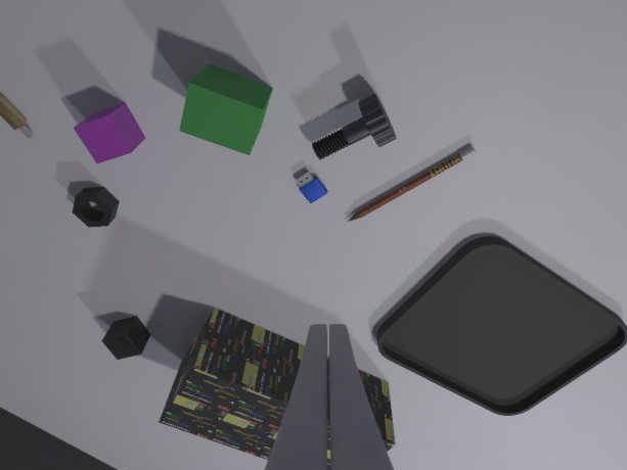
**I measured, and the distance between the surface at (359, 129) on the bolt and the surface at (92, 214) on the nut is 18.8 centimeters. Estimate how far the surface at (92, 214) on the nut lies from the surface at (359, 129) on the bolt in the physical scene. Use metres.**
0.188 m

